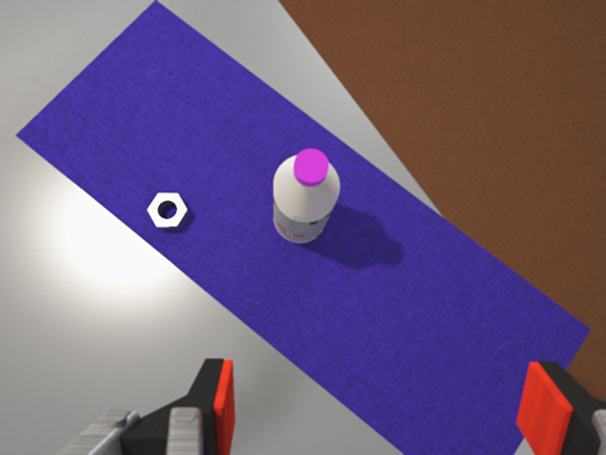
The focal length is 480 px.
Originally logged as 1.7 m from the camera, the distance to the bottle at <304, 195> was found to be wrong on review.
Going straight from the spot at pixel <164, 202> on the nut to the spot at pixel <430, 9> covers 1.477 m.
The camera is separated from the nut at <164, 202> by 0.563 m.
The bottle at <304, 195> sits 0.428 m from the camera.
